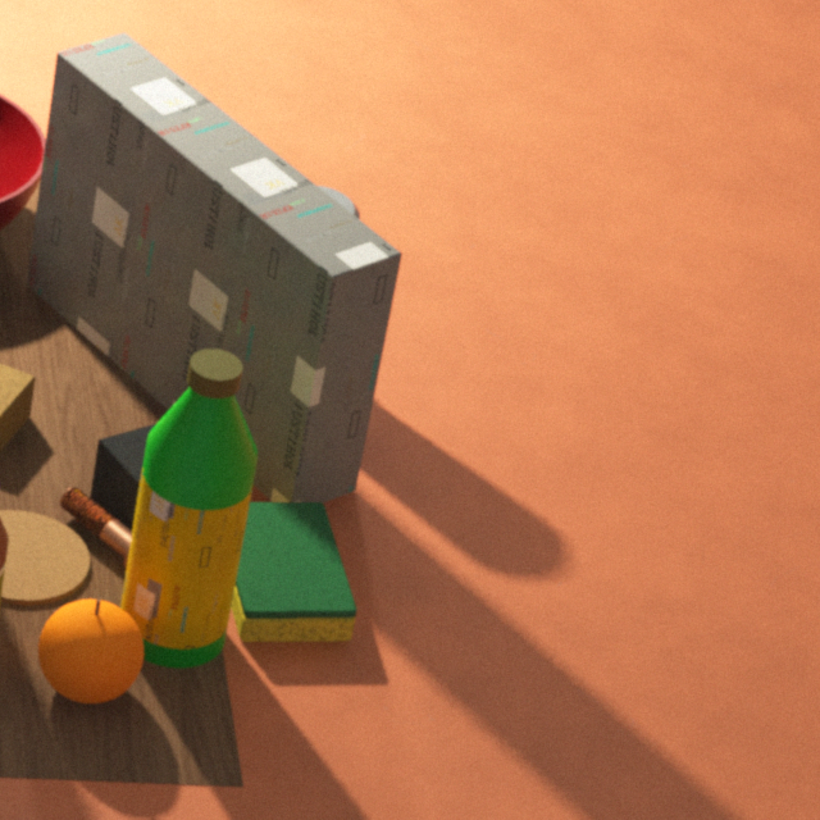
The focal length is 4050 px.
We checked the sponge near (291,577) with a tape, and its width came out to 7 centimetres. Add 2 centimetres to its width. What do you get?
9 centimetres
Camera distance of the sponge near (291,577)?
258 centimetres
